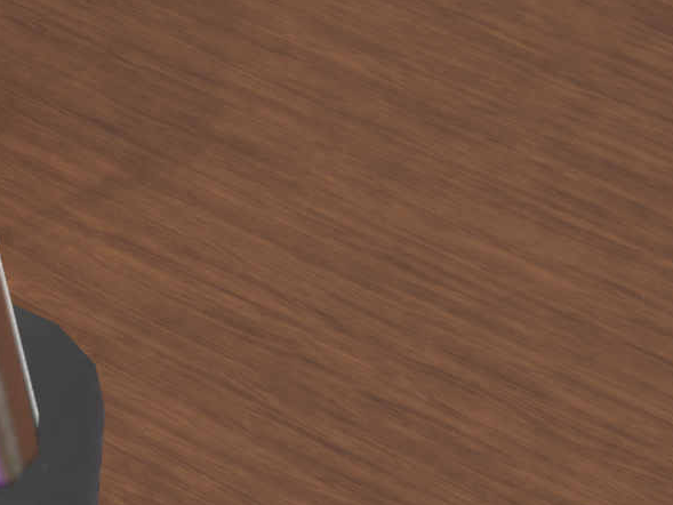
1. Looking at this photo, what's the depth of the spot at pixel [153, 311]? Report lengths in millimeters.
2097 mm.
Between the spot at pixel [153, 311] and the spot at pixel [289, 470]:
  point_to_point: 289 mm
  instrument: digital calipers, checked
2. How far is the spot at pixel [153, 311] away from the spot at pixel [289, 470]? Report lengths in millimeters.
289 mm.
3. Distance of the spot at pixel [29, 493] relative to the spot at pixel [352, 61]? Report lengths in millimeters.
2169 mm.
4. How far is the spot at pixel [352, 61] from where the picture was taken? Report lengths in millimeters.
2594 mm.
